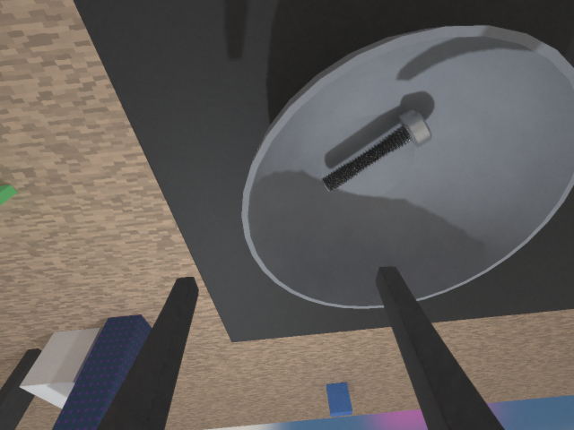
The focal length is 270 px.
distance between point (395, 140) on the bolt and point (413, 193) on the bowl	60 millimetres
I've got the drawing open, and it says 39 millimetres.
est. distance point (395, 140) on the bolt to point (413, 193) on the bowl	39 millimetres
